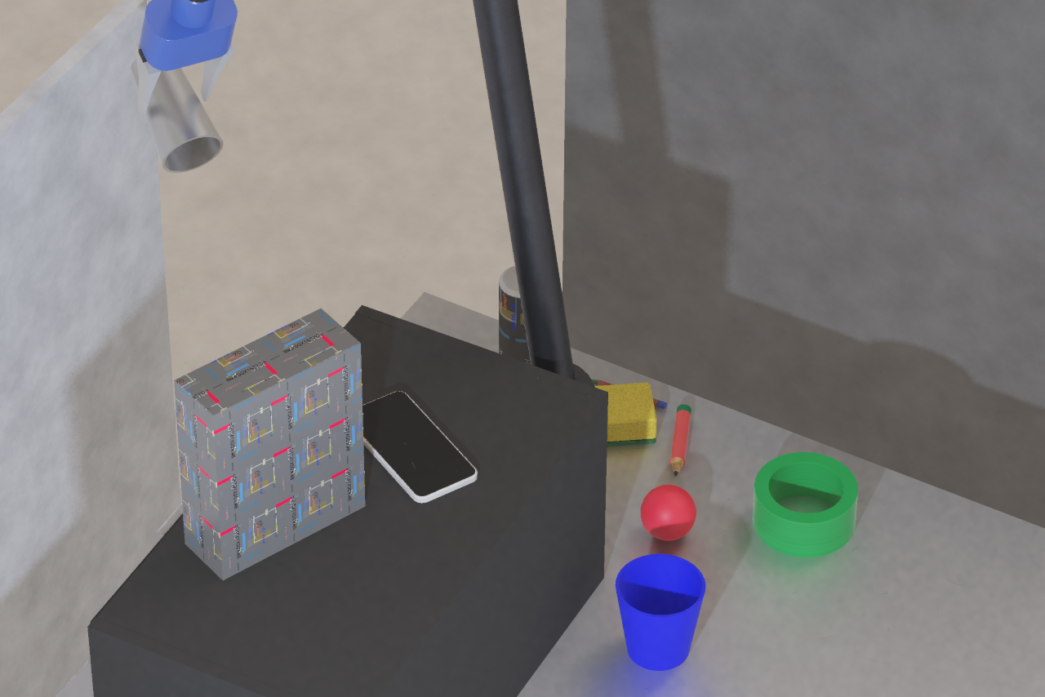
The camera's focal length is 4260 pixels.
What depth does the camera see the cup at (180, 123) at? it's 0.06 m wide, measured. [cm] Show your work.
Real size ≈ 6.0 cm (your figure)
Edges: (152, 135), (202, 106)
Apparent size = √((202 - 152)² + (135 - 106)²) = 58 px
Depth = focal length × real size / apparent size = 4260 × 6.0 / 58 = 440.7 cm
